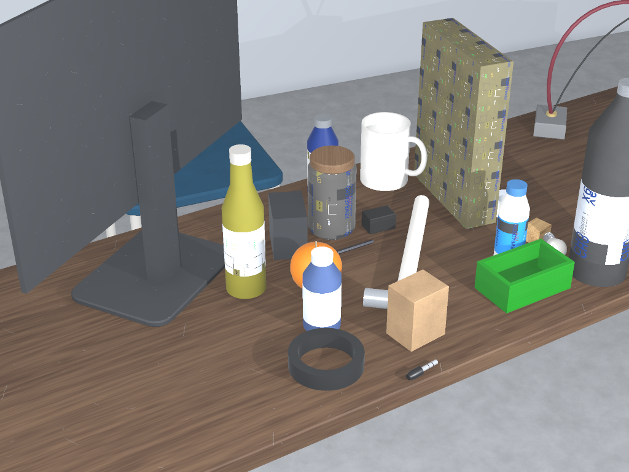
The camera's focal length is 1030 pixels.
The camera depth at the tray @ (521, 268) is 1.6 meters.
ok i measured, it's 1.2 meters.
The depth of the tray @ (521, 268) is 1.2 meters.
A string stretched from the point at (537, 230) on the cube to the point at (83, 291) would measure 0.5 meters.
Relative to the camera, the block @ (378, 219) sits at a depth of 1.3 meters.
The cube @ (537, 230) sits 1.2 meters from the camera.
